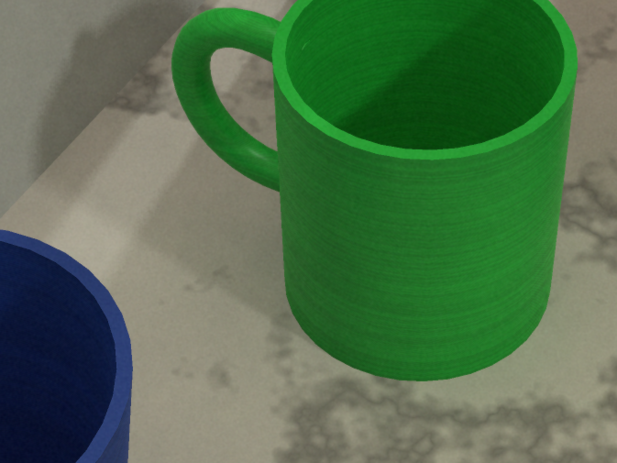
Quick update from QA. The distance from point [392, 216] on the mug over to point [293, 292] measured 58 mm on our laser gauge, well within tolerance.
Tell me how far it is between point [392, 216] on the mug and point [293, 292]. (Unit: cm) The answer is 5.8 centimeters.
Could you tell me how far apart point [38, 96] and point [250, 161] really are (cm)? 6.2 centimeters
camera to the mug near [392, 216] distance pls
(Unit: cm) 37.7 centimeters.
